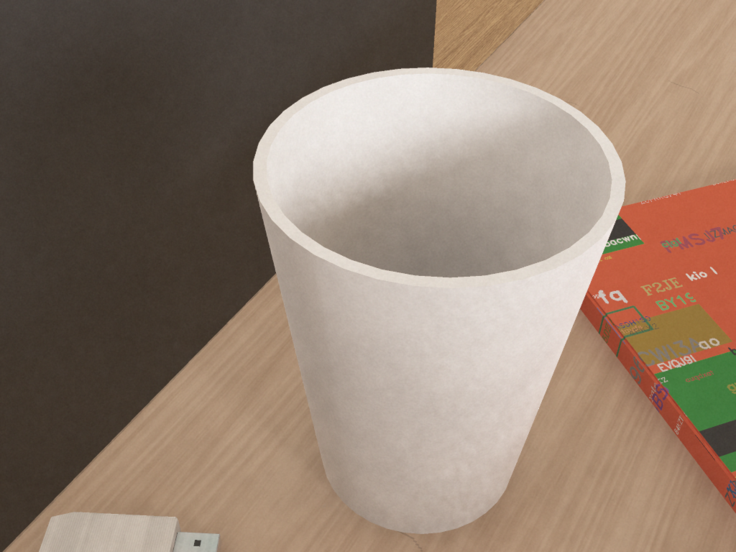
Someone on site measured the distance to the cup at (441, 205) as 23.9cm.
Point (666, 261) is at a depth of 30.5cm.
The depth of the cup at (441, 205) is 23.9cm.
